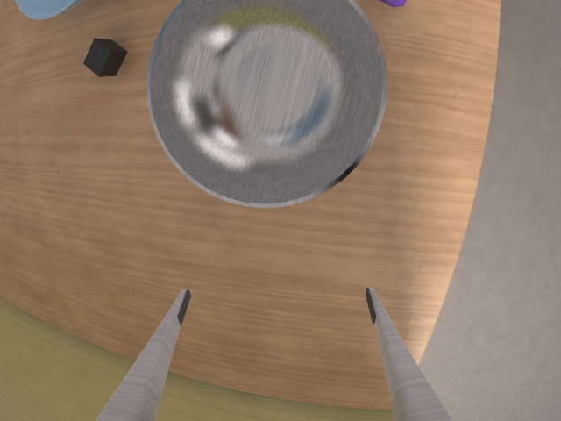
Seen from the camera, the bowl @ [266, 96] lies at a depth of 226 millimetres.
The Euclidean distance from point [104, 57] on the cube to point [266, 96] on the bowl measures 142 millimetres.
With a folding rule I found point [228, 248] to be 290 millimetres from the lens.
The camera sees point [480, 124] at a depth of 203 millimetres.
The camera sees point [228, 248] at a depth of 290 millimetres.
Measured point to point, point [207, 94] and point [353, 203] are 142 millimetres apart.
